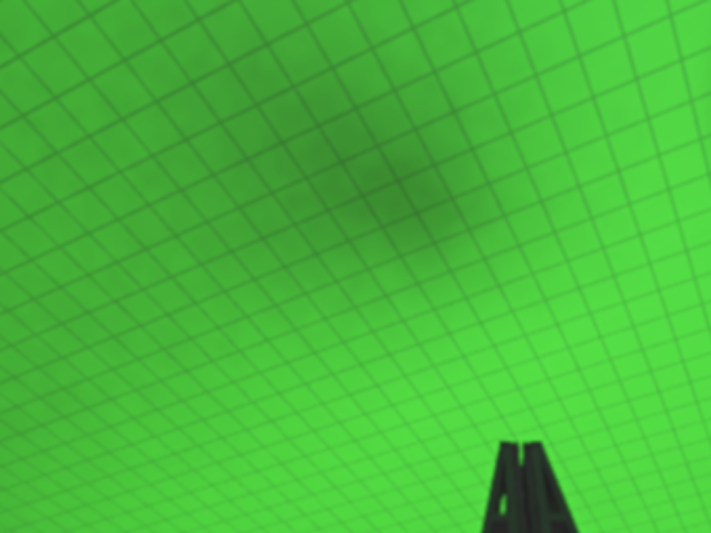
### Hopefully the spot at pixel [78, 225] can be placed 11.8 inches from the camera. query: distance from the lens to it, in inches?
9.4

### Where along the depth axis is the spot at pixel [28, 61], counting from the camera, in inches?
8

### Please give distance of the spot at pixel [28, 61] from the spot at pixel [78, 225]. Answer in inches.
2.3

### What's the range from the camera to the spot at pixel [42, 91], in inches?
8.2

